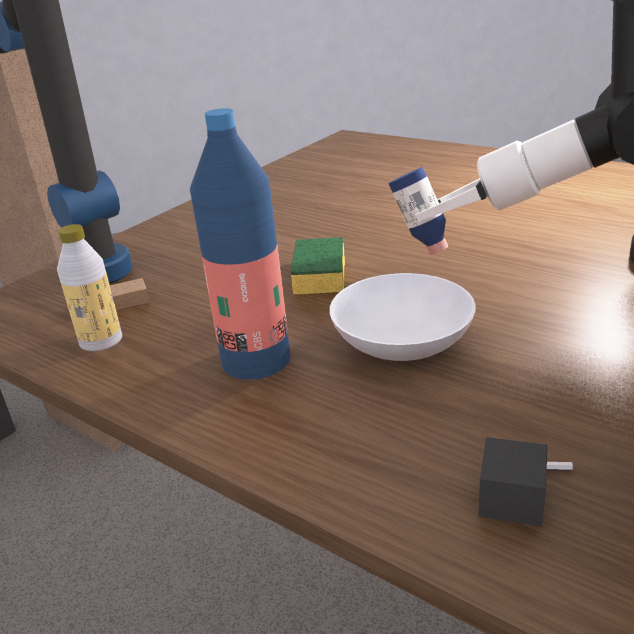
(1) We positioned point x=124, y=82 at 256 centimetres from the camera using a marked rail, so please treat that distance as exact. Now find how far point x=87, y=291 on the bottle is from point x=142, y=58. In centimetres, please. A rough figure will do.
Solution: 213
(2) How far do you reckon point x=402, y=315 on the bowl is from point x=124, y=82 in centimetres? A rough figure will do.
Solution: 220
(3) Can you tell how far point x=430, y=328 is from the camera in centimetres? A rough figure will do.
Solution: 67
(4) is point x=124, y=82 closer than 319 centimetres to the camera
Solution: yes
